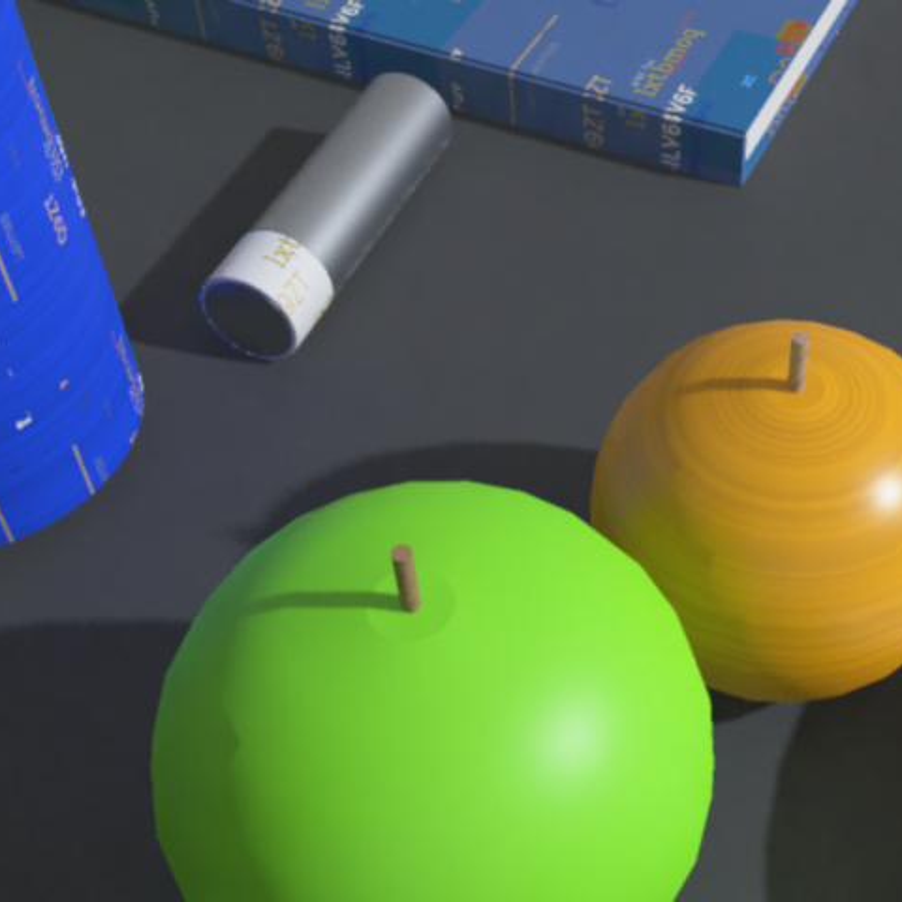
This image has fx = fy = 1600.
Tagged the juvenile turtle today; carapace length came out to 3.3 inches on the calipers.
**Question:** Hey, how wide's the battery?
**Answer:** about 0.8 inches

